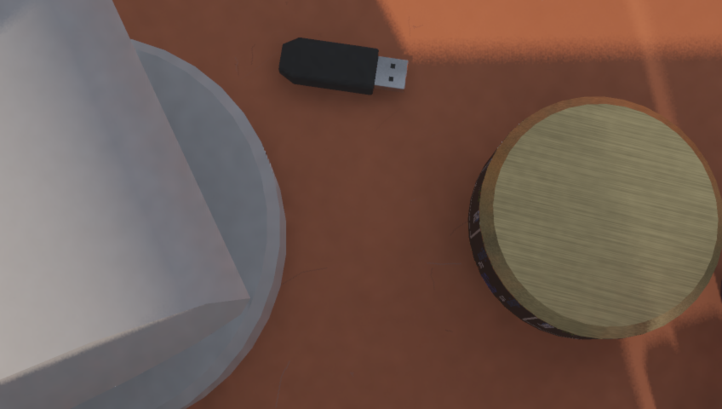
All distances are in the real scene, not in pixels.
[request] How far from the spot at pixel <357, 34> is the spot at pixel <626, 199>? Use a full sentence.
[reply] Going straight from the spot at pixel <626, 199> to the spot at pixel <357, 34> covers 4.8 inches.
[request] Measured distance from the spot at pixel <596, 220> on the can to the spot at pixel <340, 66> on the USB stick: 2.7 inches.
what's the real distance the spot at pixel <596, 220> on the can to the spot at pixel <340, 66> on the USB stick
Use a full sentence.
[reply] The straight-line distance between the spot at pixel <596, 220> on the can and the spot at pixel <340, 66> on the USB stick is 2.7 inches.
